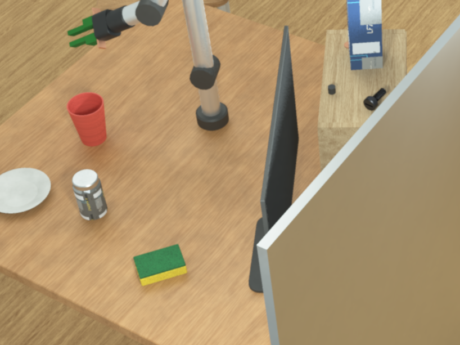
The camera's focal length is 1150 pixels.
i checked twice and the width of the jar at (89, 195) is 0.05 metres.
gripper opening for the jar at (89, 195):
0.05 metres
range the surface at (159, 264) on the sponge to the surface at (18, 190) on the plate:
0.38 metres
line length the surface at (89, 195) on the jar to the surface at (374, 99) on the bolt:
0.55 metres
